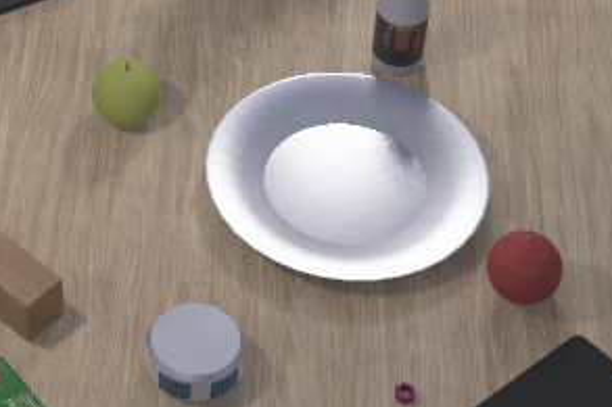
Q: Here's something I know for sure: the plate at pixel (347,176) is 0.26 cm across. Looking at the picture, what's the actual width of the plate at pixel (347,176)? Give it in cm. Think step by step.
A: 0.26 cm can't be right, so I'll go by the picture.
Depth ≈ 181.0 cm
Edges: (207, 177), (487, 177)
Size in pixels = 487 − 207 = 280 px
Focal length ≈ 1920 px
Physical size = depth × size in pixels / focal length = 181.0 × 280 / 1920 = 26.4 cm
